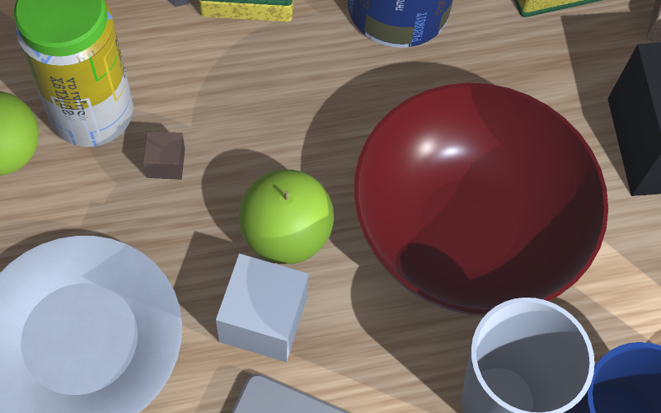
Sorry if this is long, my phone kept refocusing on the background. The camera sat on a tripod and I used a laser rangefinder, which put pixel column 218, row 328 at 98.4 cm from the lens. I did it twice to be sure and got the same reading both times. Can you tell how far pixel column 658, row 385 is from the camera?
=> 96.8 cm
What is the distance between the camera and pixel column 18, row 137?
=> 103.3 cm
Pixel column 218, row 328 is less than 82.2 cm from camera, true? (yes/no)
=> no
